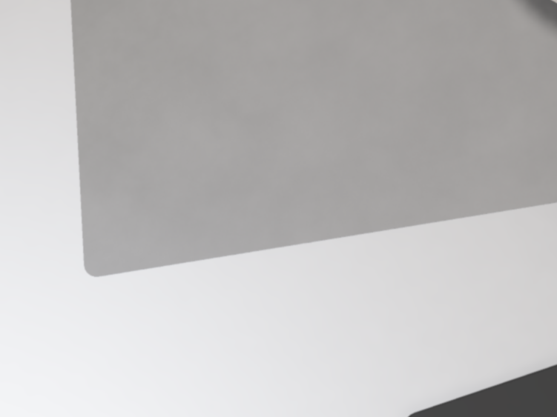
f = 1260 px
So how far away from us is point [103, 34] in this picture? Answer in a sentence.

It's about 99 cm away.

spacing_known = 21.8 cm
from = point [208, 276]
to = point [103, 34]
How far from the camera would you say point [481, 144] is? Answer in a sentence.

The camera is 89.2 cm from point [481, 144].

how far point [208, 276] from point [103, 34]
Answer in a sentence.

It comes to 21.8 cm.

